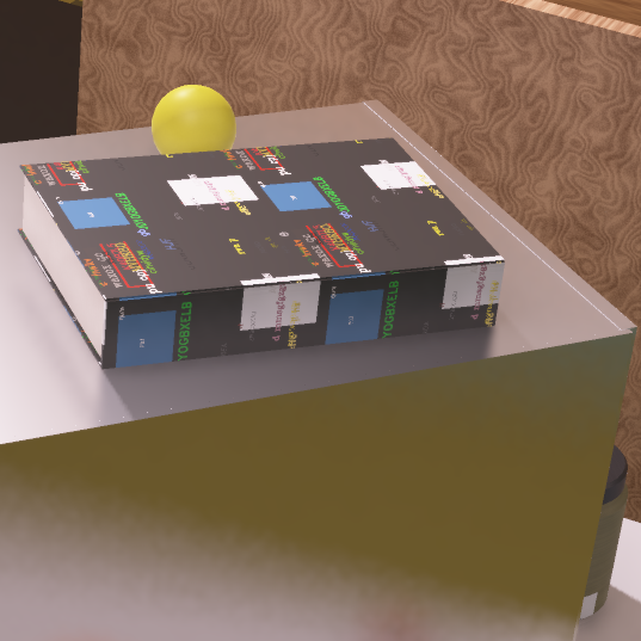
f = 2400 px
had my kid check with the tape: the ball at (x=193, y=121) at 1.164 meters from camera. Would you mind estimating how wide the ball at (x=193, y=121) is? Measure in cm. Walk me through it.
Distance from the camera ≈ 116.4 cm (given)
Opposite edges: (152, 121), (233, 115)
Span in pixels = √((233 − 152)² + (121 − 115)²) = 81 px
Actual span = distance from the camera × span in pixels ÷ focal length = 116.4 × 81 ÷ 2400 = 3.9 cm
